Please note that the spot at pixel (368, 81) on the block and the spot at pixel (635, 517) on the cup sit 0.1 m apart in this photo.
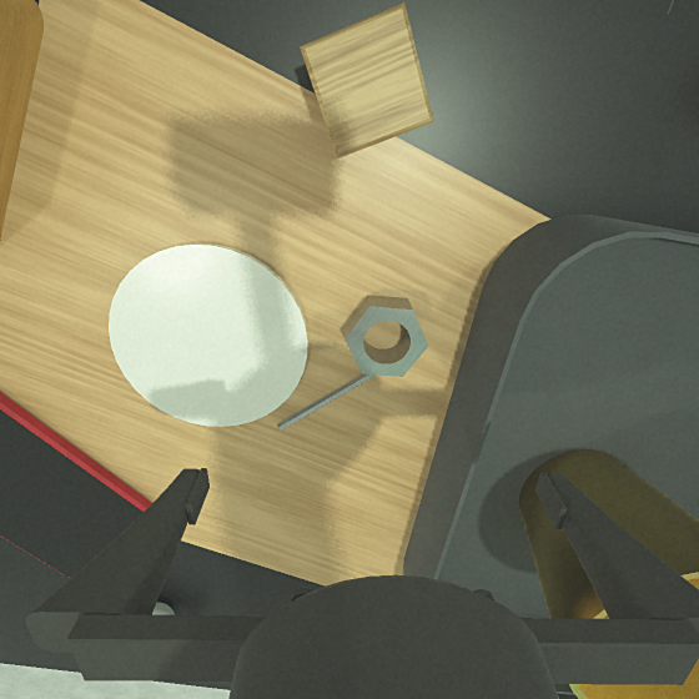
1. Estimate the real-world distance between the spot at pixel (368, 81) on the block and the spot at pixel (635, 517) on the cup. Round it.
0.1 m
